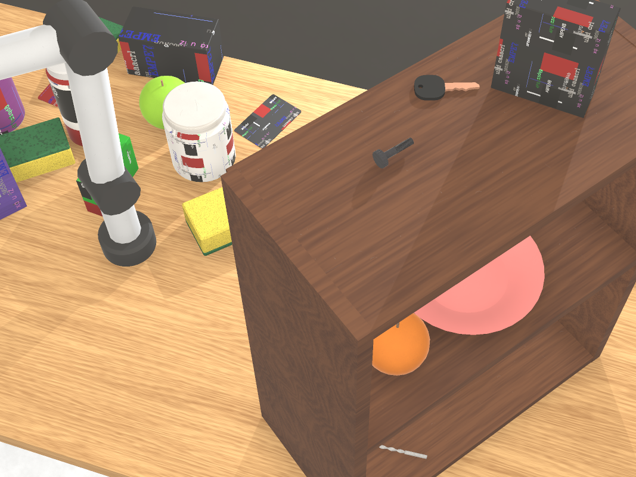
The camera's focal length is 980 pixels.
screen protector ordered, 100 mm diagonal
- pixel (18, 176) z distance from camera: 1309 mm
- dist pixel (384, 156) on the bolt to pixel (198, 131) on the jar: 533 mm
